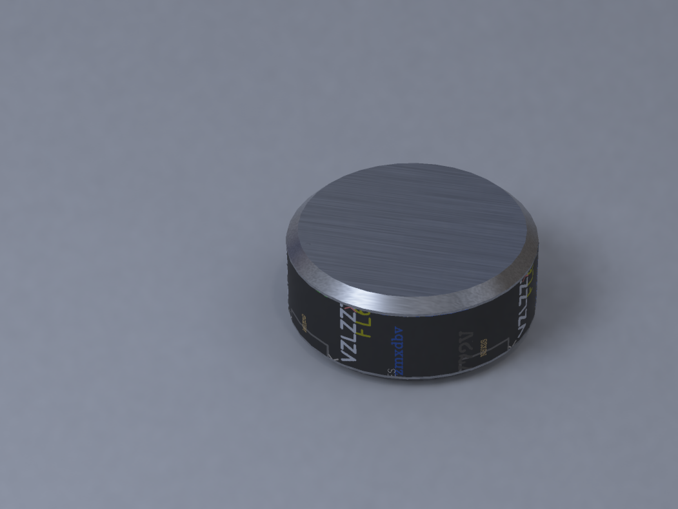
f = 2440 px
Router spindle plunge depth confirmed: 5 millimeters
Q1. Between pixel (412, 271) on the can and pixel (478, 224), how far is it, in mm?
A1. Straight line: 35 millimeters.

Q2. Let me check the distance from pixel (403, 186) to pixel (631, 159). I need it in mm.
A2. About 115 millimeters apart.

